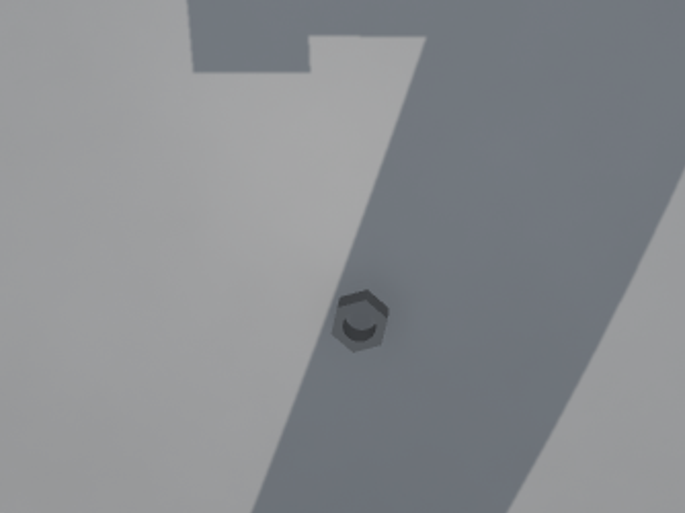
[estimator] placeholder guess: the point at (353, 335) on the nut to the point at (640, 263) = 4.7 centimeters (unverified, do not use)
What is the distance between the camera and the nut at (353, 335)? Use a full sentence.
The depth at the nut at (353, 335) is 29.3 centimeters.
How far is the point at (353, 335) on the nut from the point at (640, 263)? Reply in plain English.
Straight-line distance, the point at (353, 335) on the nut to the point at (640, 263): 9.3 centimeters.
